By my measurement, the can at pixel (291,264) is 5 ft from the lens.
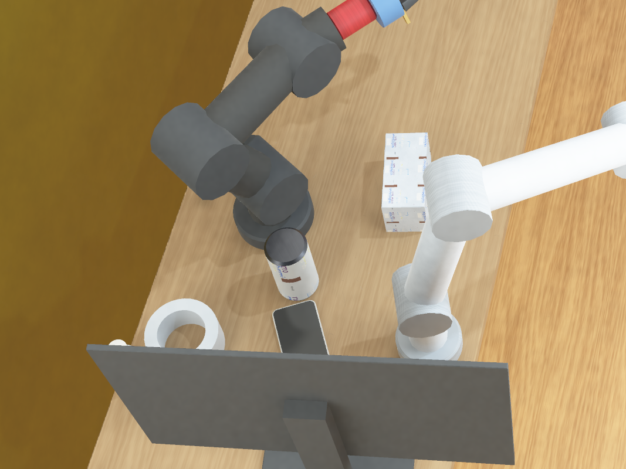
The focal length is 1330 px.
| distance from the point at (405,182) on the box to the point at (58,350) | 2 ft |
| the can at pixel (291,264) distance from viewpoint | 5 ft |
